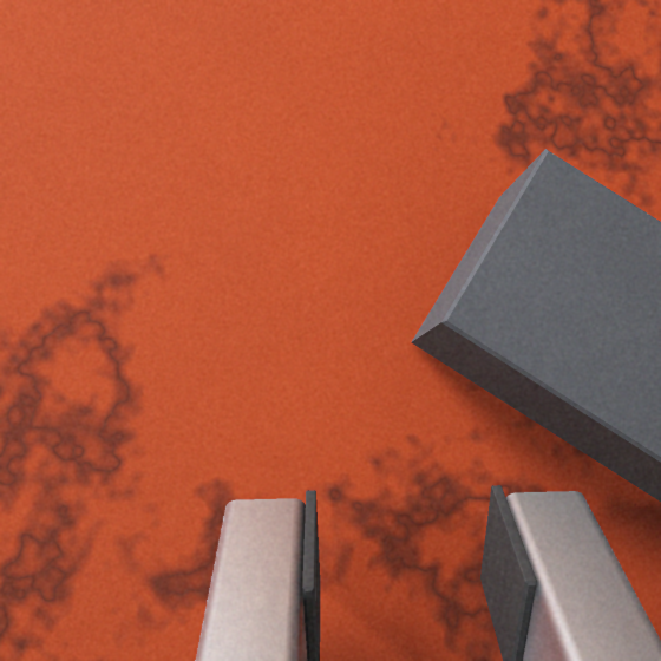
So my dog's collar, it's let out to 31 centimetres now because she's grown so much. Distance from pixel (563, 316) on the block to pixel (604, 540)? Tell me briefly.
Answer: 3.5 centimetres
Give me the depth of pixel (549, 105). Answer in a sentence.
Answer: I'd estimate 13.2 centimetres.
